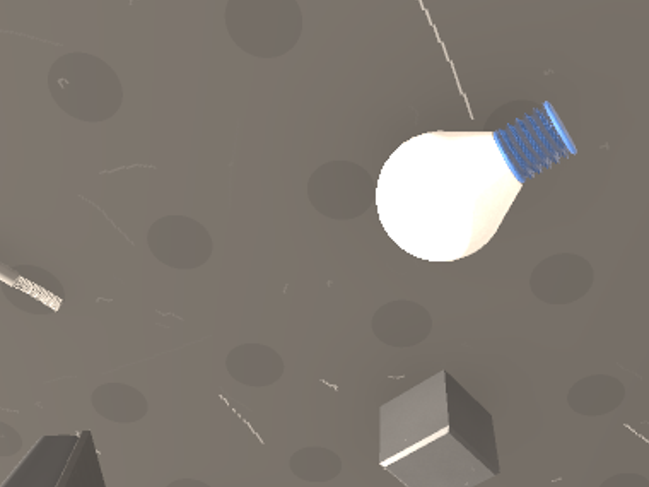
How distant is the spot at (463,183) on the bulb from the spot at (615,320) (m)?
0.098 metres
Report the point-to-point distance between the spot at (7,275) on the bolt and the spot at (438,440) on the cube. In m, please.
0.152 metres
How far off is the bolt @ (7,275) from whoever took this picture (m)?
0.26 metres
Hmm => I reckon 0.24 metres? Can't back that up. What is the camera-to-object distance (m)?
0.26 metres
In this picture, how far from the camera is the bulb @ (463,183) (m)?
0.202 metres
